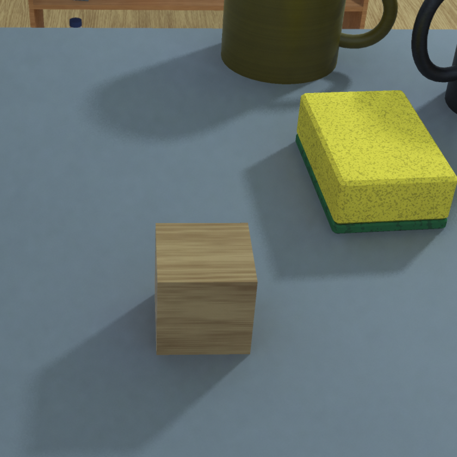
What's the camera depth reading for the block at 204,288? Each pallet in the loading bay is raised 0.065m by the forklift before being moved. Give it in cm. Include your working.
True span: about 4.5 cm
Endpoints: (154, 288), (256, 288)
Span in pixels = 256 - 154 = 102 px
Focal length: about 920 px
Depth = focal length * true span / span in pixels = 920 * 4.5 / 102 = 40.6 cm
